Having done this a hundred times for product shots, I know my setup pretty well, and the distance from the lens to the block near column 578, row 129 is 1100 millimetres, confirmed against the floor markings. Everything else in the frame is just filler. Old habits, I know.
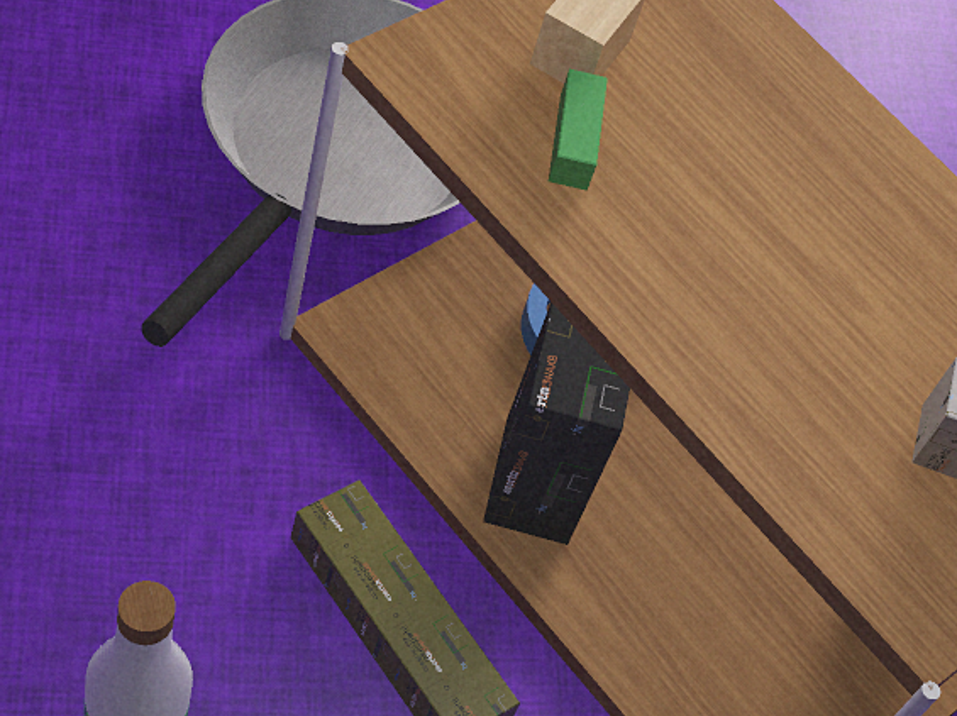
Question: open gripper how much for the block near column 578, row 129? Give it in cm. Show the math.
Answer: Distance from the camera ≈ 110.0 cm (your figure)
Endpoints: (556, 126), (599, 133)
Size in the image = sqrt((599 - 556)^2 + (133 - 126)^2) = 44 px
Focal length ≈ 1910 px
Real size = distance from the camera * size in the image / focal length = 110.0 * 44 / 1910 = 2.5 cm
